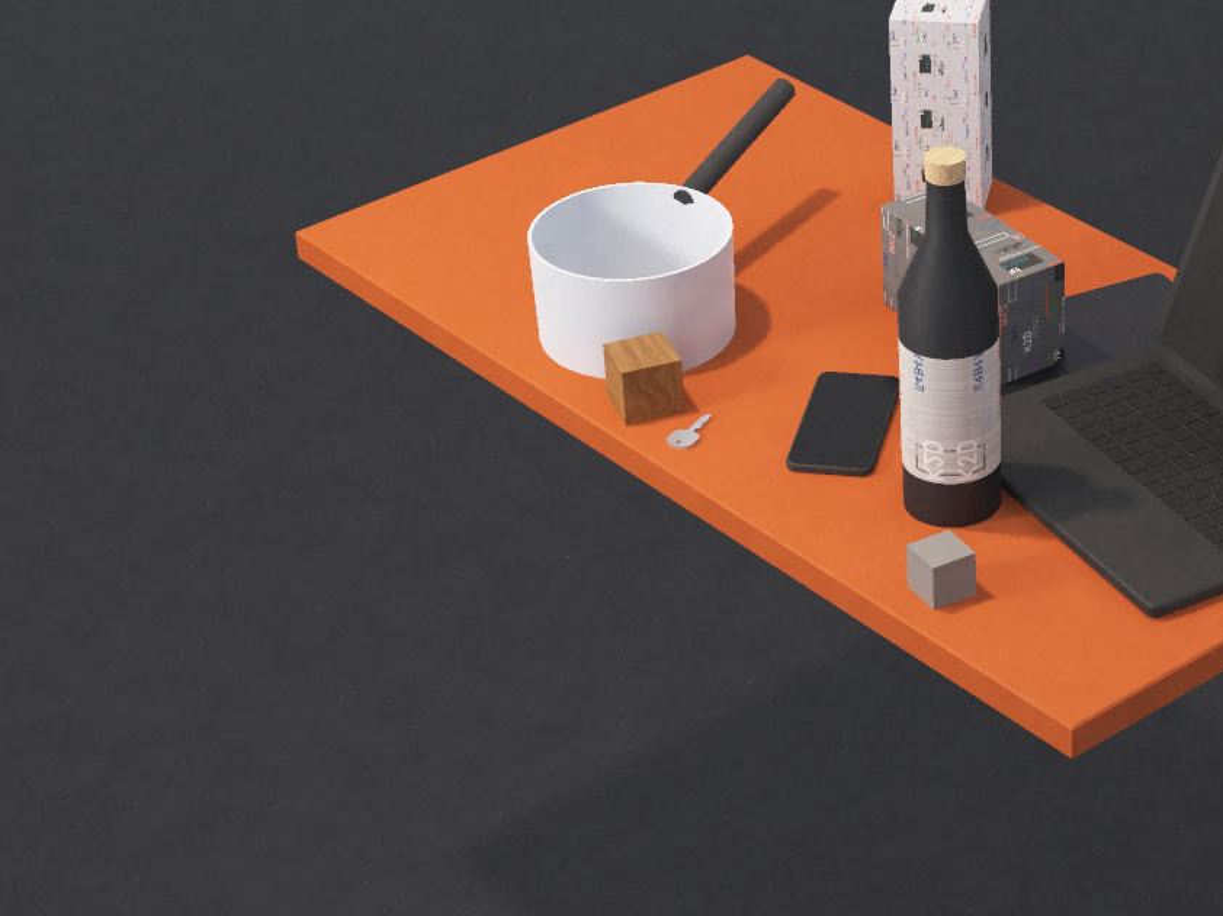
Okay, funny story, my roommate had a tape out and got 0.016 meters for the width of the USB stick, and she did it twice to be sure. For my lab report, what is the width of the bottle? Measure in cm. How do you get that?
Depth ≈ 256.3 cm
Opposite edges: (898, 338), (998, 336)
Size in pixels = √((998 − 898)² + (338 − 336)²) = 100 px
Focal length ≈ 3440 px
True size = depth × size in pixels ÷ focal length = 256.3 × 100 ÷ 3440 = 7.5 cm
